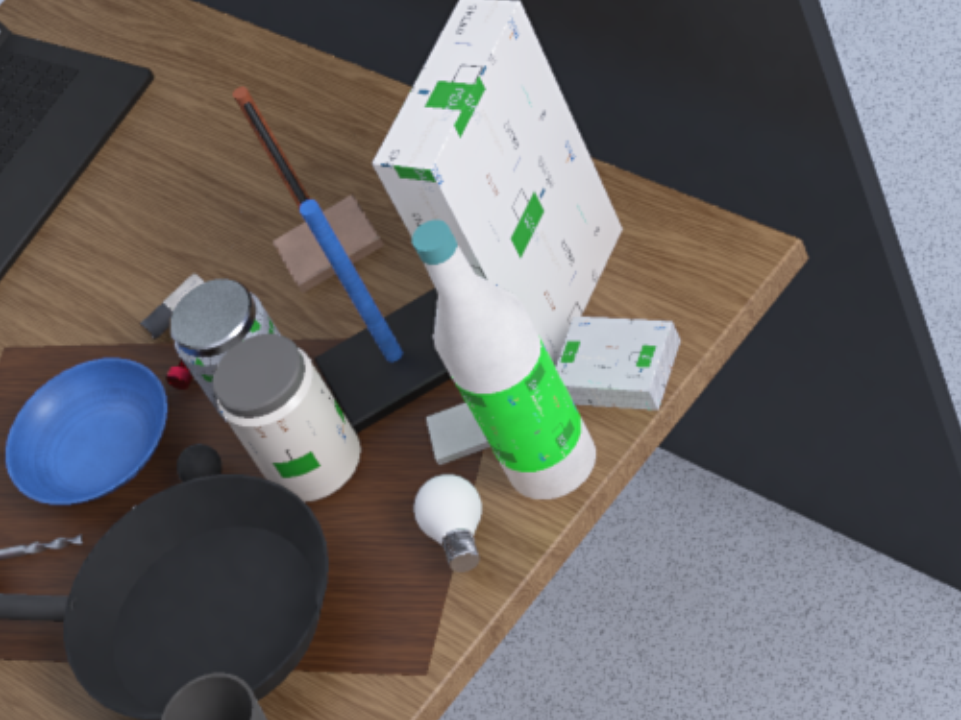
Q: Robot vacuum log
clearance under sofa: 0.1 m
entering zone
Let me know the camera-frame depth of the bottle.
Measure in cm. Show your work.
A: Real size ≈ 7.3 cm
Edges: (454, 379), (538, 336)
Size in pixels = √((538 − 454)² + (379 − 336)²) = 94 px
Focal length ≈ 2630 px
Depth = focal length × real size / size in pixels = 2630 × 7.3 / 94 = 204.2 cm
